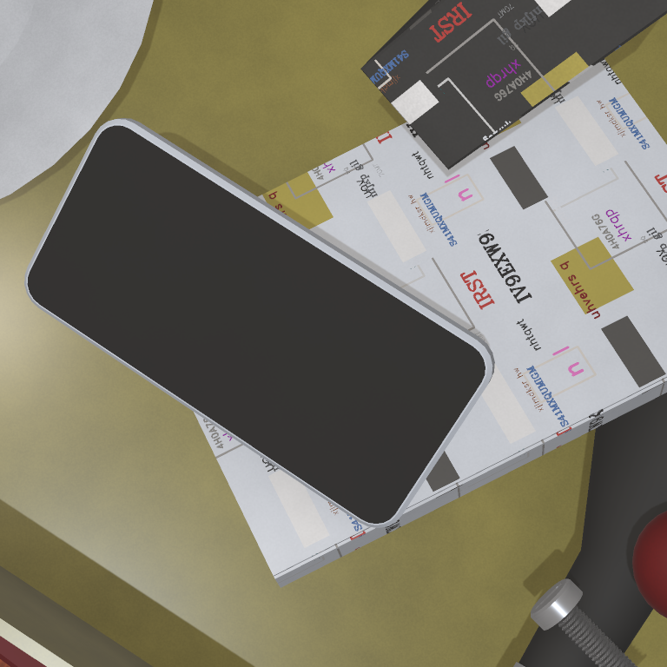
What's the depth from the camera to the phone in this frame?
18.3 inches

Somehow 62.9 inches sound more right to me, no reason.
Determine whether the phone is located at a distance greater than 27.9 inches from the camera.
nope

